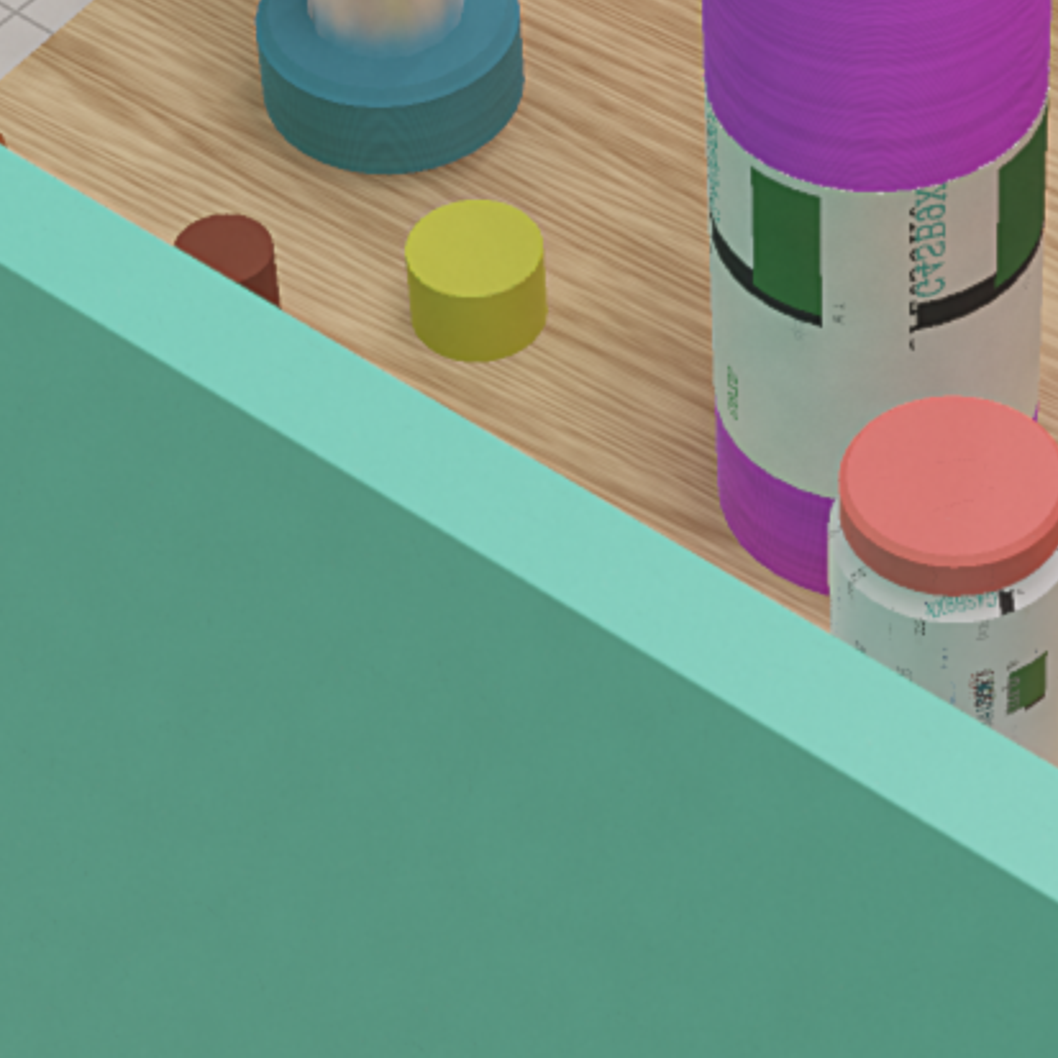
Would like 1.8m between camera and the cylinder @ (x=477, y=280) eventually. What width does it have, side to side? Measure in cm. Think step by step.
Depth ≈ 144.5 cm
Edge pixels: (408, 287), (543, 275)
Size in the image = sqrt((543 - 408)^2 + (287 - 275)^2) = 136 px
Focal length ≈ 5160 px
Actual size = depth * size in the image / focal length = 144.5 * 136 / 5160 = 3.8 cm
